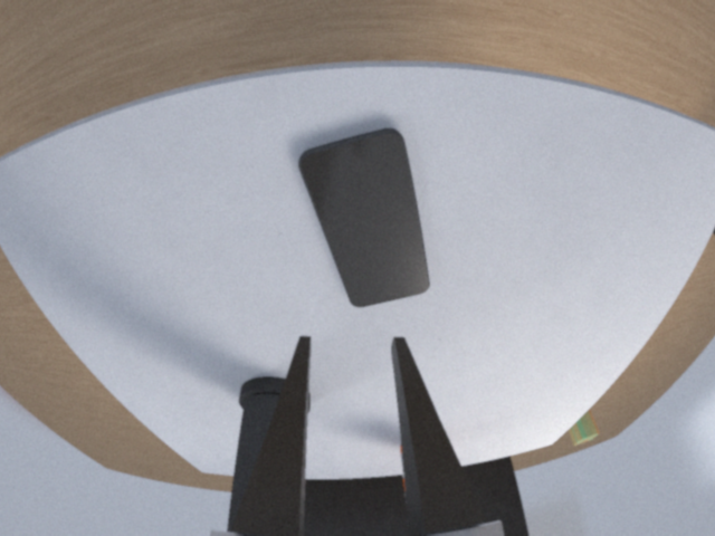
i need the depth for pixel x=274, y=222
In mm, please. 236
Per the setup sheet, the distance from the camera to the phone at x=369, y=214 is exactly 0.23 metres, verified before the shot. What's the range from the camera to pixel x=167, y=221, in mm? 228
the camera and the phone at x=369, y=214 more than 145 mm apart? Yes.
